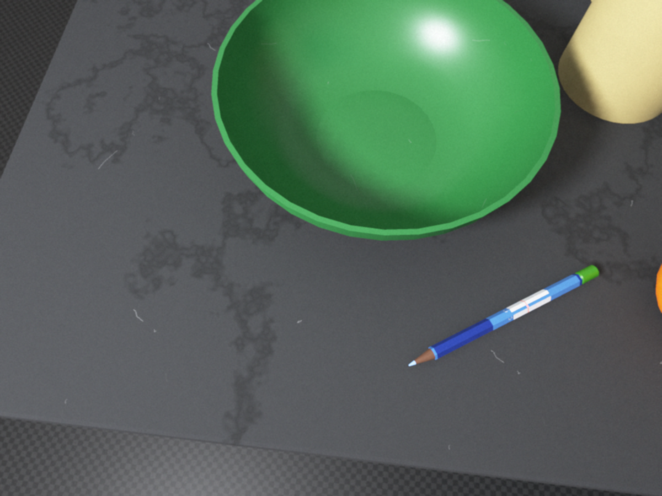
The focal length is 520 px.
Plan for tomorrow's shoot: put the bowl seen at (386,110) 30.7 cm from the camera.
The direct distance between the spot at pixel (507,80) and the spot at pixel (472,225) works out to 9.3 cm.
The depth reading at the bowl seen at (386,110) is 34.8 cm.
